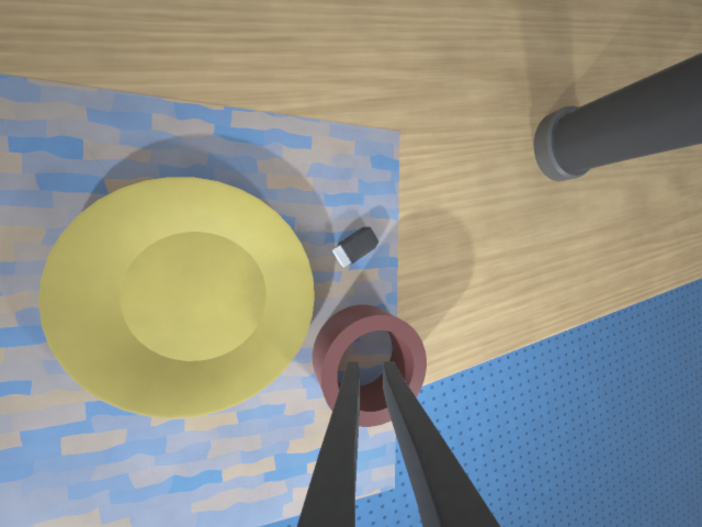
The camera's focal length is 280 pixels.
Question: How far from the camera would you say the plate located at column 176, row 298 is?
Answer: The depth is 0.24 meters.

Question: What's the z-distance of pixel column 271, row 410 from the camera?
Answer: Roughly 0.273 meters from the viewpoint.

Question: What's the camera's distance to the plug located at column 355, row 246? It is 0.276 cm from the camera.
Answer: 0.276 cm can't be right. It looks like about 0.276 meters.

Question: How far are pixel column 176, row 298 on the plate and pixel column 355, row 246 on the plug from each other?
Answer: About 0.168 meters.

